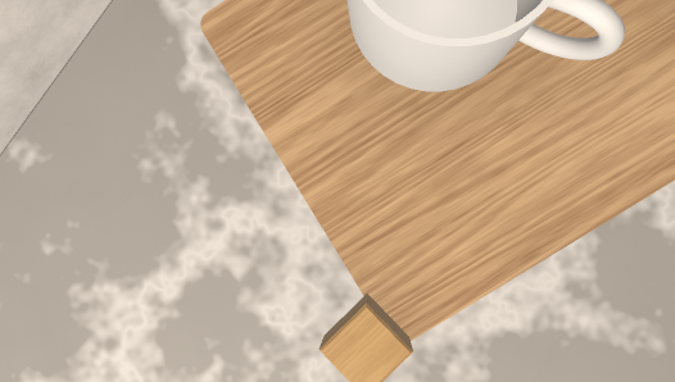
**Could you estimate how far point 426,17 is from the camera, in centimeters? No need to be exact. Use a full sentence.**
The distance between the lens and point 426,17 is 28 cm.

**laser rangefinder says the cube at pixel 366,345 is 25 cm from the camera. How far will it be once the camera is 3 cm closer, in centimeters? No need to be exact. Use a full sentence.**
That would be 22 cm.

